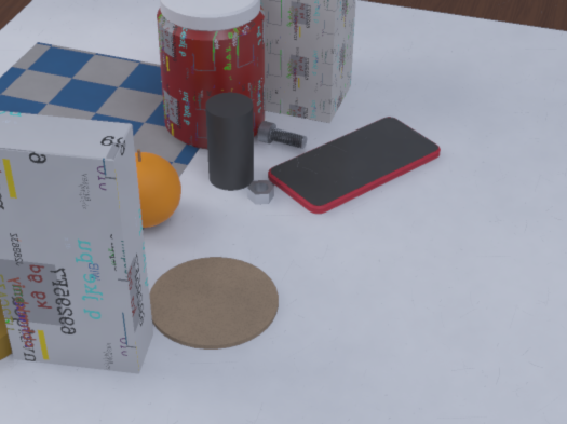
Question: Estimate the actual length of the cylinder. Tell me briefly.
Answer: About 0.079 metres.

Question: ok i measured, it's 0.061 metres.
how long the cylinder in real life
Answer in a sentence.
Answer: No need to estimate: it's 0.061 metres.

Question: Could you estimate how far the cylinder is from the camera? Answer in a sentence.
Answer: It's 0.627 metres away.

